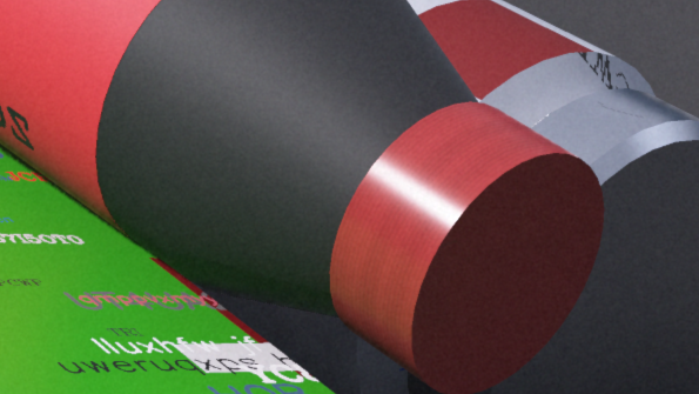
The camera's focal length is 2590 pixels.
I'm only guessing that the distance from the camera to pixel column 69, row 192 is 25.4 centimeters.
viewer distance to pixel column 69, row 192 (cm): 31.5
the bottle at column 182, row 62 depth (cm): 29
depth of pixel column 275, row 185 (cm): 28.5
